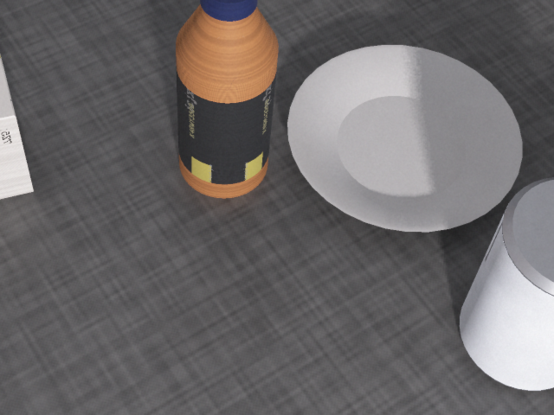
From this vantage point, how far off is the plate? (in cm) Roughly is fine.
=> 66 cm
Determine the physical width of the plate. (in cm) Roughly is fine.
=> 15 cm
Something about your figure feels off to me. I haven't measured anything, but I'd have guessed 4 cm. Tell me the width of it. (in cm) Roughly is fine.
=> 15 cm
